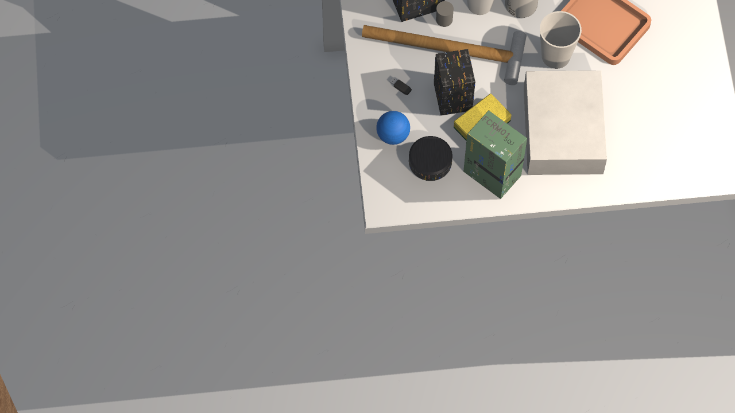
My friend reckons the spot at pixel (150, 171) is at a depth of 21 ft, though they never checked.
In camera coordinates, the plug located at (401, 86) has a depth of 14 ft.
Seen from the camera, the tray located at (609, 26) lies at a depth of 14.2 ft.
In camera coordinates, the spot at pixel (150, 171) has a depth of 17.2 ft.
